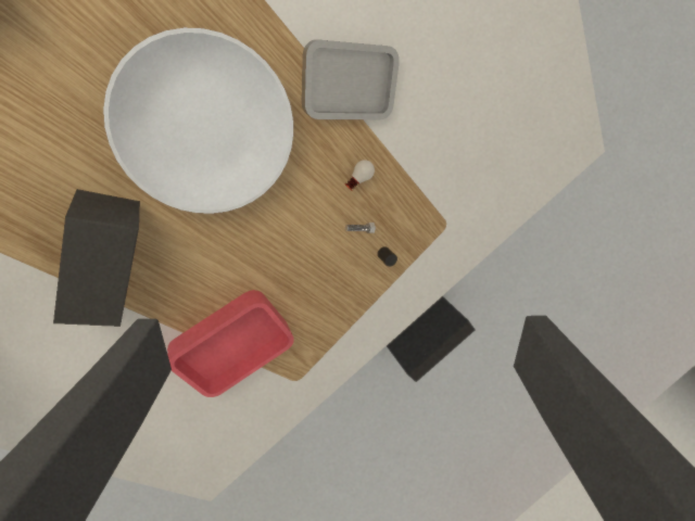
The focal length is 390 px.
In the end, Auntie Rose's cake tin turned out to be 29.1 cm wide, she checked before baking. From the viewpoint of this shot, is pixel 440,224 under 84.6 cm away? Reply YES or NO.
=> YES
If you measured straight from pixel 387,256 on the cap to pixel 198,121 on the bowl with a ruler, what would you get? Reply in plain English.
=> I'd say 25.9 cm.
